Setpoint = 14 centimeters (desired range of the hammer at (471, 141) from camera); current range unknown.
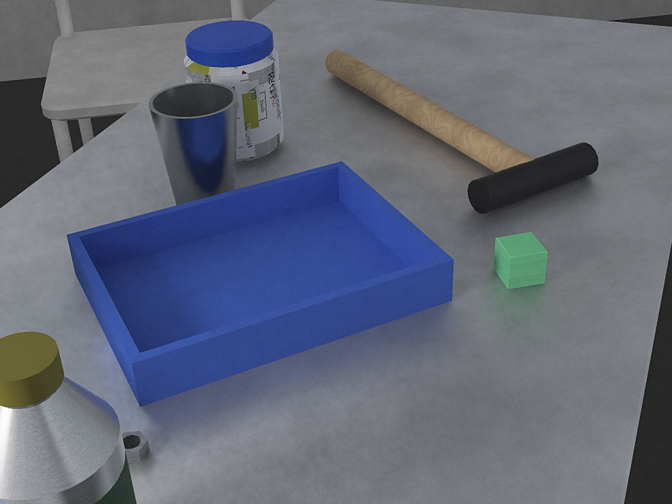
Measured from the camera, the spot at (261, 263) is 67.2 centimeters away.
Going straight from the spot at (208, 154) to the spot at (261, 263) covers 9.5 centimeters.
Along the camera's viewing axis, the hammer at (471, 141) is 78.2 centimeters out.
